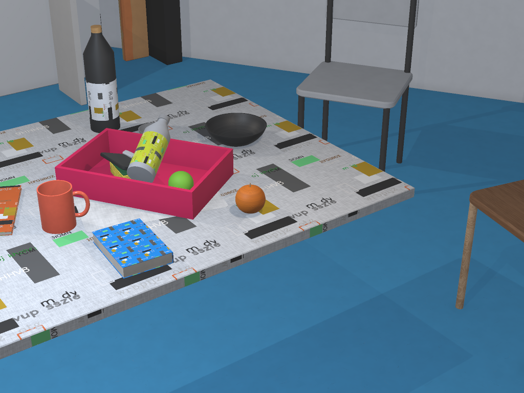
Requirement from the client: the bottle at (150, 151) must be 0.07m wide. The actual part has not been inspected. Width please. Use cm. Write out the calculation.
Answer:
Distance ≈ 208.1 cm
Opposite edges: (139, 142), (164, 153)
Size in pixels = √((164 − 139)² + (153 − 142)²) = 27 px
Focal length ≈ 840 px
Real size = distance × size in pixels / focal length = 208.1 × 27 / 840 = 6.7 cm
